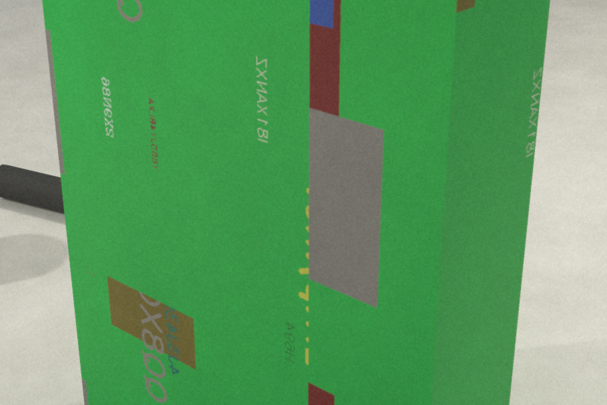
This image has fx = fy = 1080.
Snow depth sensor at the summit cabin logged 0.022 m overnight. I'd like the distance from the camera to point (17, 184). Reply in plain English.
I'd say 0.786 m.

